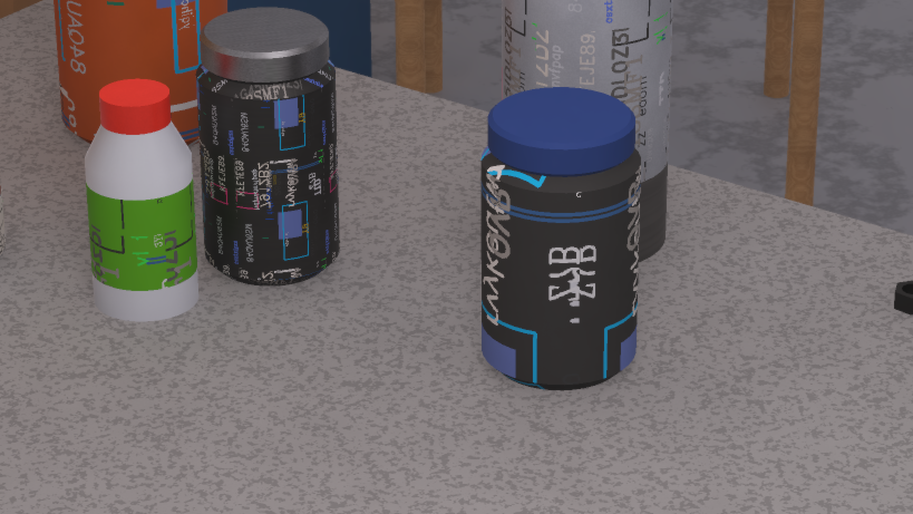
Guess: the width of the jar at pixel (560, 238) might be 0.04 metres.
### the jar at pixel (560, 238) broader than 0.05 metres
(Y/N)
Y

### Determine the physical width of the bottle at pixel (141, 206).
0.05 metres

